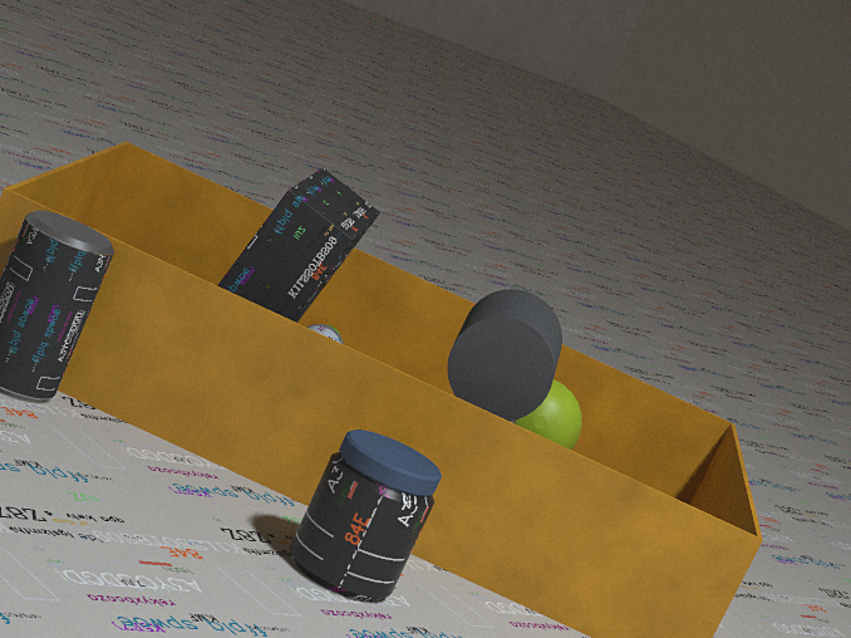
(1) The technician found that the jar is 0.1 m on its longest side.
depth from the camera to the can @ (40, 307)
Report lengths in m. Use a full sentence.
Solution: The distance from the camera to the can @ (40, 307) is 1.4 m.
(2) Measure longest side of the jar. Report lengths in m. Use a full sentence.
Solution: The span of the jar along its longest direction is 0.1 m.
